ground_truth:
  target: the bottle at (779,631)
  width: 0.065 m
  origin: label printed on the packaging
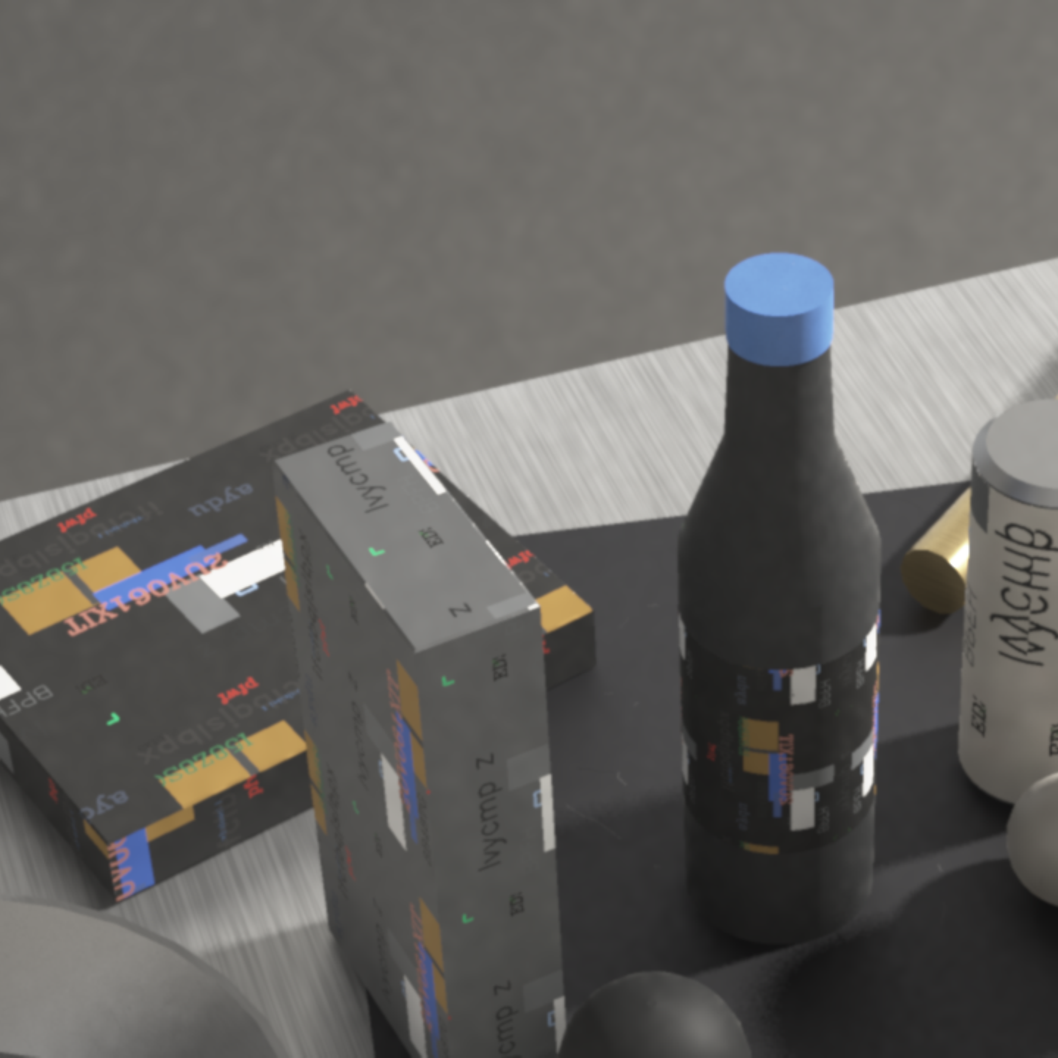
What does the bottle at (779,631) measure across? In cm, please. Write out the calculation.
Physical size = 6.5 cm (as stated)
There's nothing to calculate: the width is 6.5 cm.
